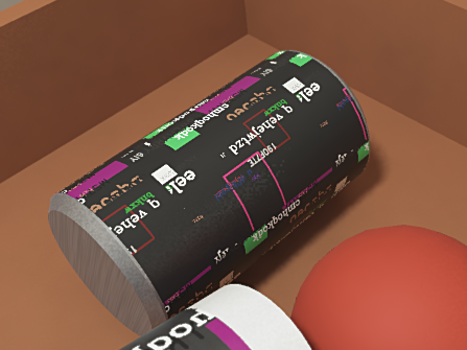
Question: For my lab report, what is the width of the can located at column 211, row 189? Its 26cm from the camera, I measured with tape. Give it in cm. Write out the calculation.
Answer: Depth = 26.0 cm, as given
Endpoints: (172, 118), (261, 256)
Span in pixels = sqrt((261 - 172)^2 + (256 - 118)^2) = 164 px
Focal length ≈ 680 px
Physical span = depth * span in pixels / focal length = 26.0 * 164 / 680 = 6.3 cm
